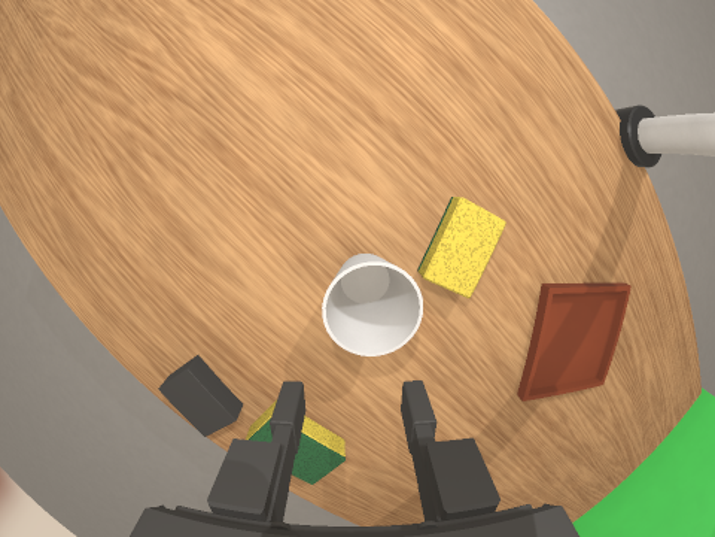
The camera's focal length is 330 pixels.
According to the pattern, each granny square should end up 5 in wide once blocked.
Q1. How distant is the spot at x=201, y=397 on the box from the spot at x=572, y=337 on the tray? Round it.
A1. 20 in

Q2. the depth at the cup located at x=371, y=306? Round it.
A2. 14 in

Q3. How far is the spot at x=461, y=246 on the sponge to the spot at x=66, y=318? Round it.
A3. 73 in

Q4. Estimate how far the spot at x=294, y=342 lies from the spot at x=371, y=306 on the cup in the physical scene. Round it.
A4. 4 in

